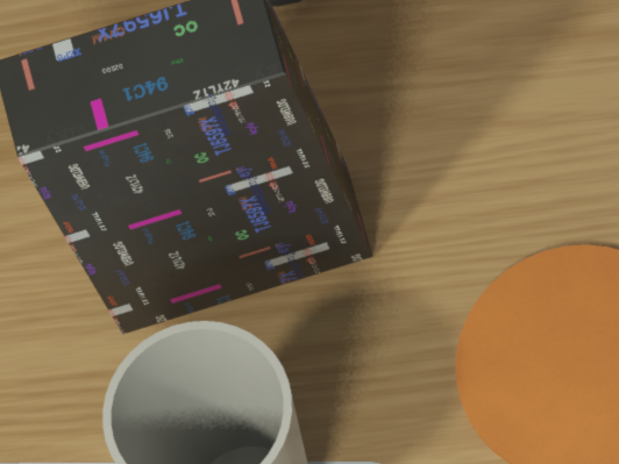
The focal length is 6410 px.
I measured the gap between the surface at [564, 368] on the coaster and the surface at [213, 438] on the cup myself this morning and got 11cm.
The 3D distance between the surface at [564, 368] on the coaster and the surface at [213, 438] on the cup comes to 11cm.
